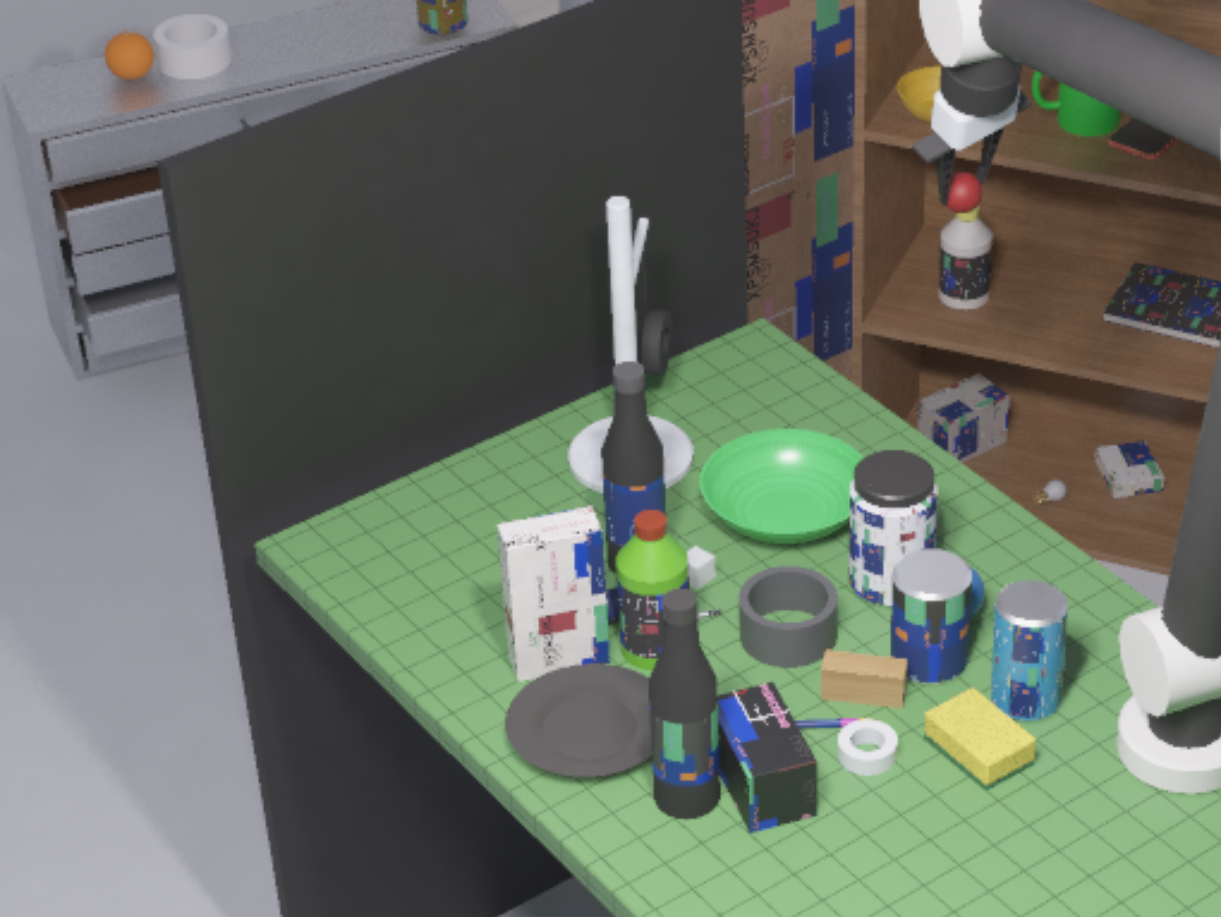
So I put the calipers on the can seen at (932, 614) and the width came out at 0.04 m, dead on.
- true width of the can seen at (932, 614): 0.04 m.
